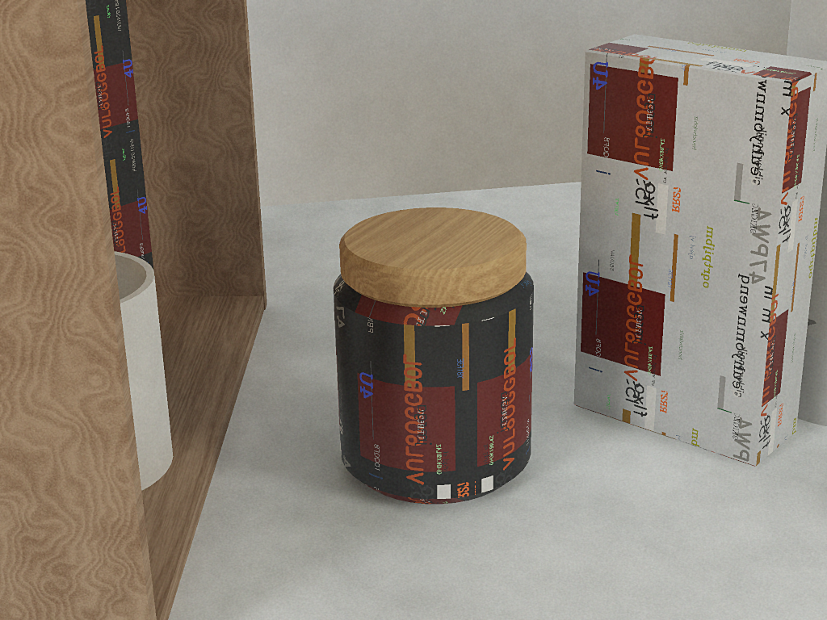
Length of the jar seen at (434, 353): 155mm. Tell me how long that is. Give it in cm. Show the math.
True size ≈ 15.5 cm (as stated)
No estimate is needed, so the answer is 15.5 cm.
